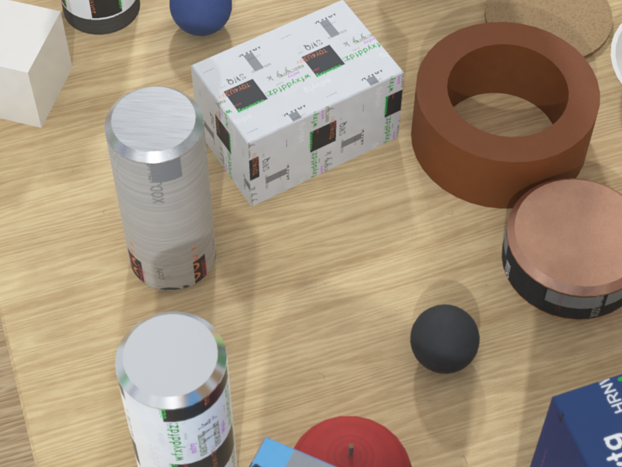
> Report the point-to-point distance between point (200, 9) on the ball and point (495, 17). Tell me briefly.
Roughly 205 millimetres in a straight line.
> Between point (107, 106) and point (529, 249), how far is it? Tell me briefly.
Around 299 millimetres.
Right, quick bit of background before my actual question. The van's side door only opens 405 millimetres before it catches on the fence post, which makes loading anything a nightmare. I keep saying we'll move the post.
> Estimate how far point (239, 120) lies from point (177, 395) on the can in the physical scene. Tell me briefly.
The distance is about 232 millimetres.
